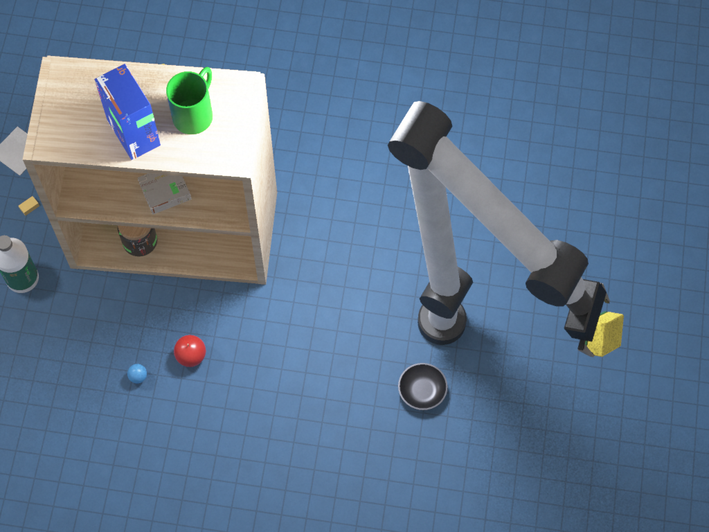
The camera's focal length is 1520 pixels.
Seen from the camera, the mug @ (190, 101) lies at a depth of 2.82 m.
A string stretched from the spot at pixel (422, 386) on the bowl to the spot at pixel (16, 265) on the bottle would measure 0.86 m.
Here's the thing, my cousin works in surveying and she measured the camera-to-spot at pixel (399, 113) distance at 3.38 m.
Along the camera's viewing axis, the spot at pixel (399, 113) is 3.38 m out.
